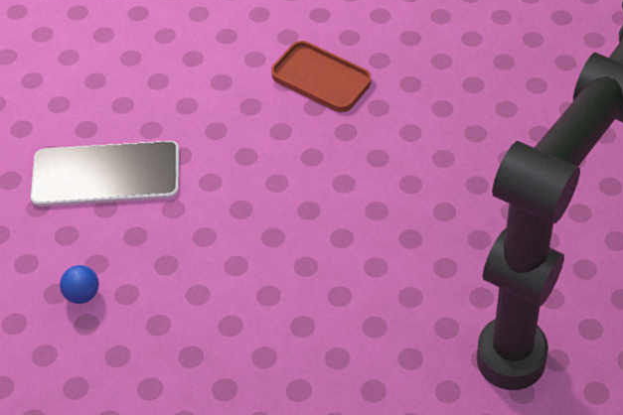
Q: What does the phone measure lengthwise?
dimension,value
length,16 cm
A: 16 cm
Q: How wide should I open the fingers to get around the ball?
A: approx. 4 cm
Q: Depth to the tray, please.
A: approx. 172 cm
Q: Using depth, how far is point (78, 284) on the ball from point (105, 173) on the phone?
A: approx. 17 cm
